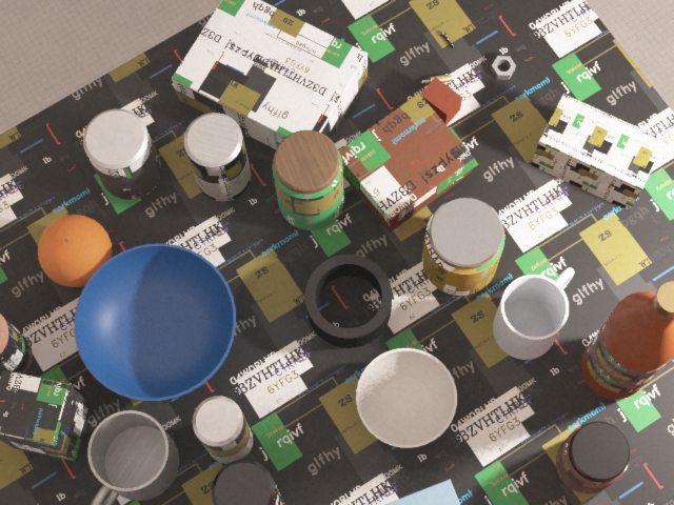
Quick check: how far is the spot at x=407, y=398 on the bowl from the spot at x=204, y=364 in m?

0.23 m.

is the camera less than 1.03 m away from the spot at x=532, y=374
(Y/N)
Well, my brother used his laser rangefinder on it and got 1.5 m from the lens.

N.

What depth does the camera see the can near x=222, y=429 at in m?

1.35 m.

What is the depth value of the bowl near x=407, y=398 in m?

1.49 m.

